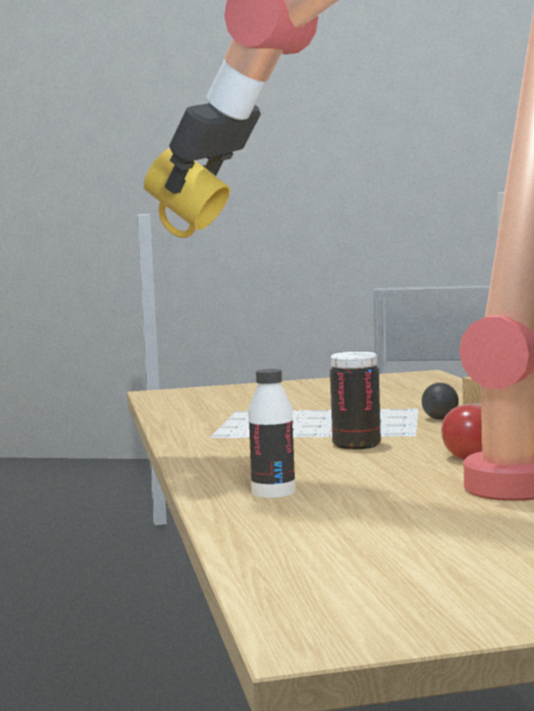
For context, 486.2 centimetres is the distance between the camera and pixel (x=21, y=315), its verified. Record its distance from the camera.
Depth: 486.2 centimetres.

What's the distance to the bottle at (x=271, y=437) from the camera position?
117.6 centimetres.

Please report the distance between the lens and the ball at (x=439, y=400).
The camera is 155.9 centimetres from the ball at (x=439, y=400).

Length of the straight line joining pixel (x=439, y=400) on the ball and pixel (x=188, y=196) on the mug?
I get 49.7 centimetres.

